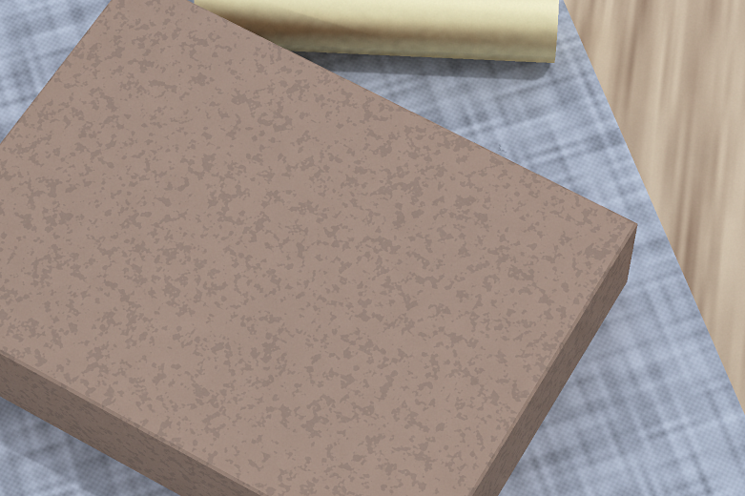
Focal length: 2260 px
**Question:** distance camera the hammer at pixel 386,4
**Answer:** 26.9 in

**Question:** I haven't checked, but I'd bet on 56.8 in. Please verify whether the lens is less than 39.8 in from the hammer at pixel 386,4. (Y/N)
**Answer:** Y

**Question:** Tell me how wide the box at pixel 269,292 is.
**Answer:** 6.8 in

